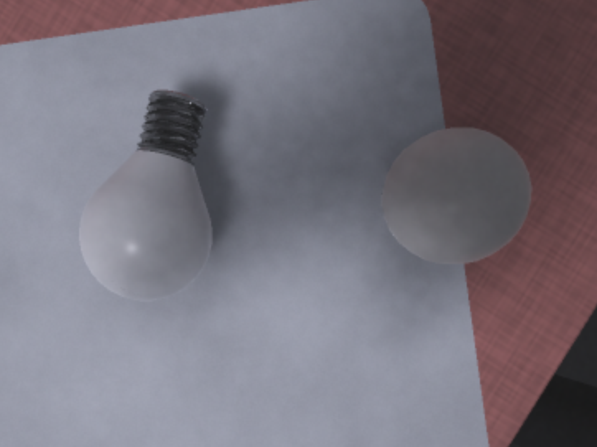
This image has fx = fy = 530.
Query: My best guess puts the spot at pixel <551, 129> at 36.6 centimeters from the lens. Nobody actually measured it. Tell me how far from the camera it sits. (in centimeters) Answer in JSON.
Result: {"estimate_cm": 28.1}
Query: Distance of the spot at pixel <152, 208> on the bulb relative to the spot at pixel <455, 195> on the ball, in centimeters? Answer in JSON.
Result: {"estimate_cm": 11.3}
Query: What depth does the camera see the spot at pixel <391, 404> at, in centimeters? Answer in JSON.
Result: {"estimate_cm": 25.7}
